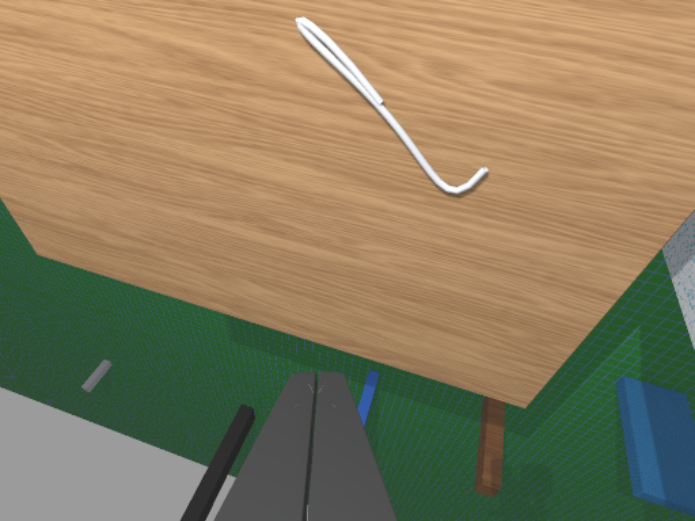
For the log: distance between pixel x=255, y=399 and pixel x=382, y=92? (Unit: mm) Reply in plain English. The straight-line distance between pixel x=255, y=399 and pixel x=382, y=92 is 2682 millimeters.
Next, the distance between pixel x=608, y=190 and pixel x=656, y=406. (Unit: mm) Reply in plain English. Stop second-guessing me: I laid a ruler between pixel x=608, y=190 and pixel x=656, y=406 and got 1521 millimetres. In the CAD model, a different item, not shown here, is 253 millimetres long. Measured point to point, pixel x=608, y=190 and pixel x=656, y=406 are 1521 millimeters apart.
